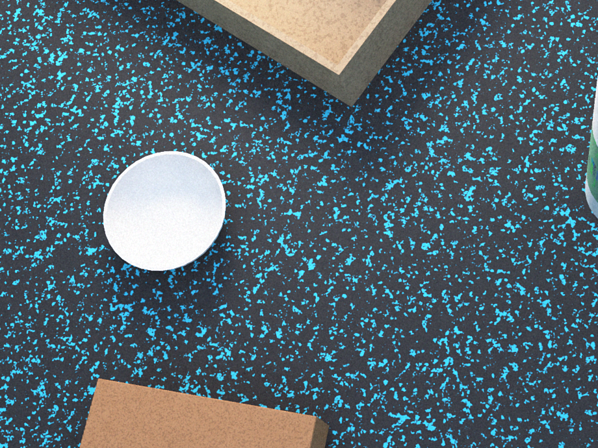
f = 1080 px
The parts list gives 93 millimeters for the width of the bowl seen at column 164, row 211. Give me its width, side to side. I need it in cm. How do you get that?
True size ~ 9.3 cm (given)
So the width is 9.3 cm.
